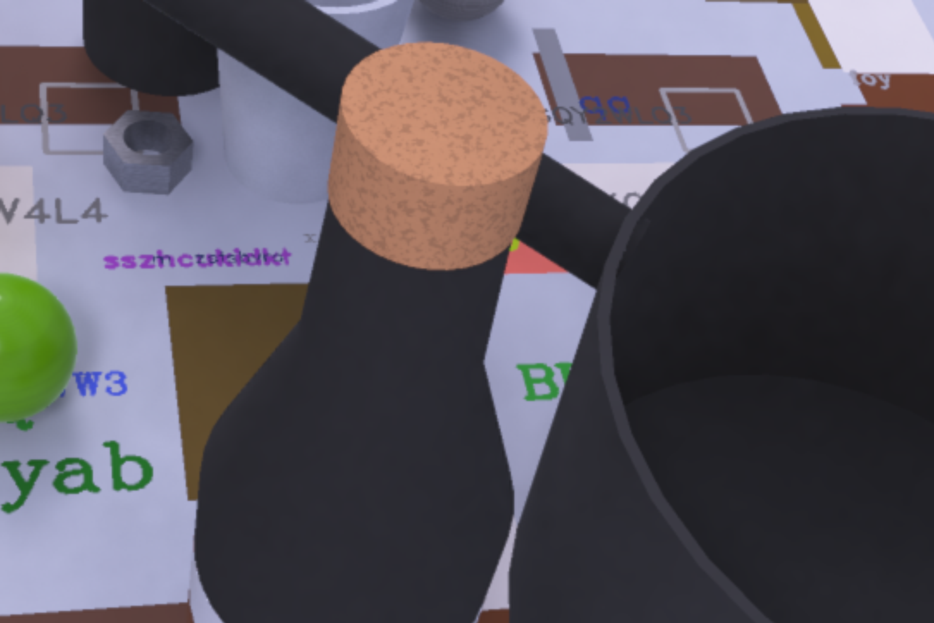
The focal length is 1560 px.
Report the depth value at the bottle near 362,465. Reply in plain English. 10.2 inches, roughly.
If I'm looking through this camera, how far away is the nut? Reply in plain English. I'd estimate 20.8 inches.
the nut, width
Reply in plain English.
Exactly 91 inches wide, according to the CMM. Roughly 1.1 inches. The 91 inches figure must have the wrong number or unit.
